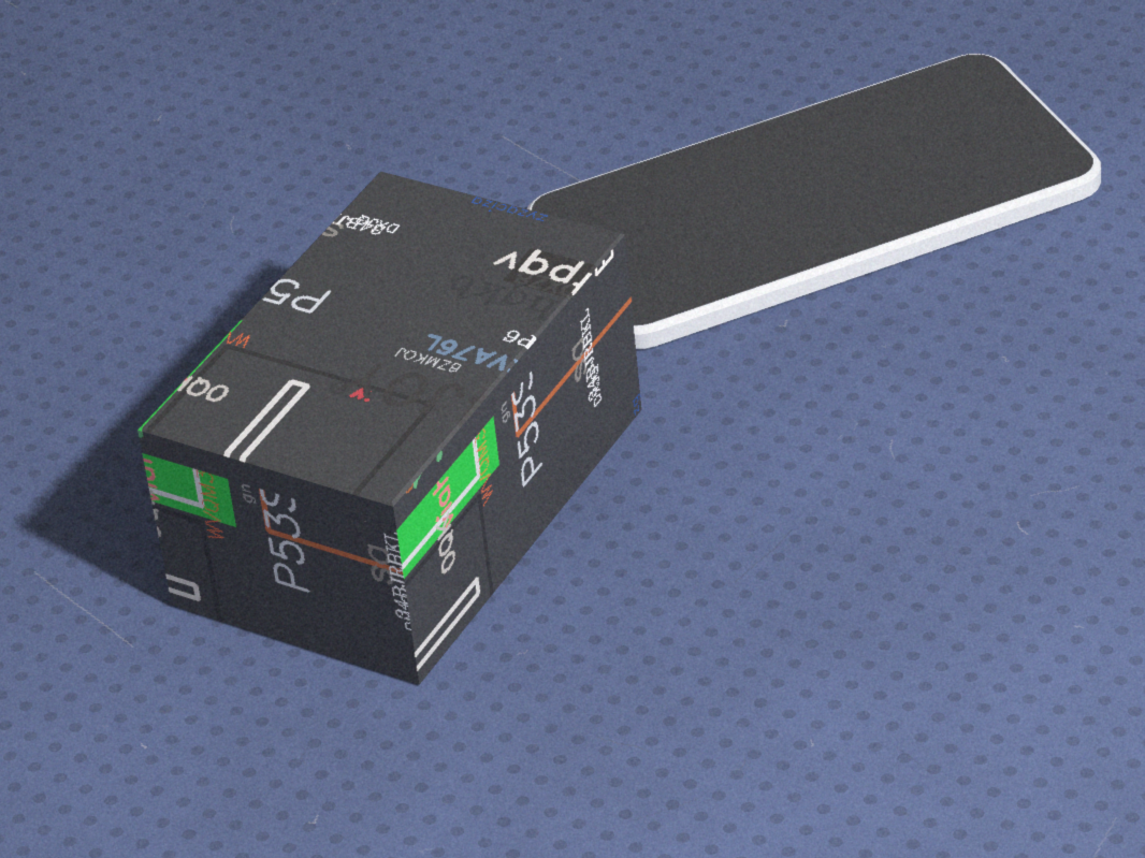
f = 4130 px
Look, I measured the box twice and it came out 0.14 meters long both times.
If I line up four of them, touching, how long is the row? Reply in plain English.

It works out to 0.56 meters.

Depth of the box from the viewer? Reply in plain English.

That's 1.045 meters.

